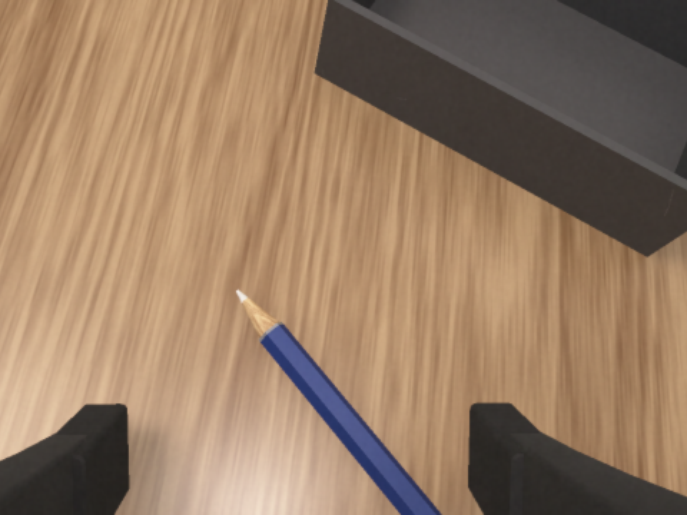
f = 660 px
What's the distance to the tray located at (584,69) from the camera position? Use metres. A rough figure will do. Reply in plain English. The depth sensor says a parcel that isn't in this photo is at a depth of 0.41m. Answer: It's about 0.22m away.
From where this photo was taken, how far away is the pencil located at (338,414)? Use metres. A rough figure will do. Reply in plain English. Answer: About 0.16m from the camera.
